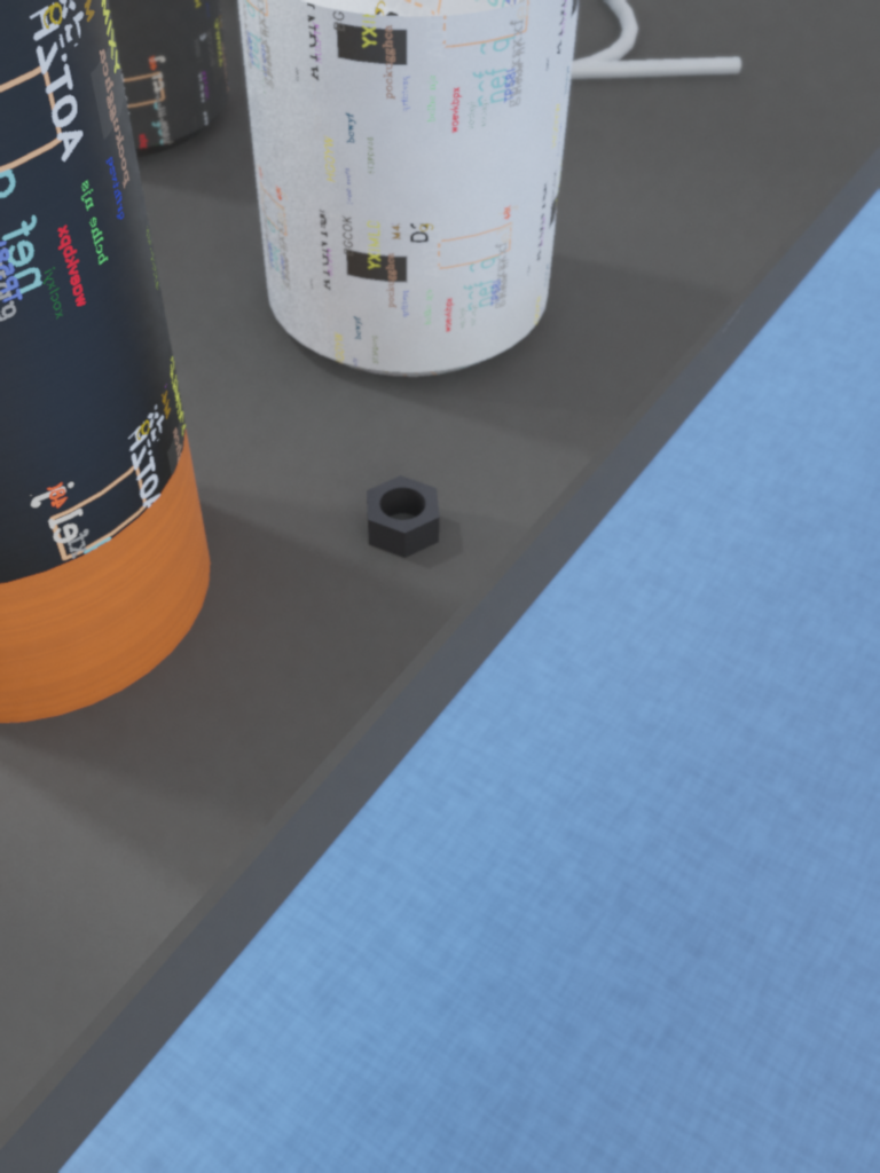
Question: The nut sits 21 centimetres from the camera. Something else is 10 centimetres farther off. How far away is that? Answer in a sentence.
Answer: That would be 31 centimetres.

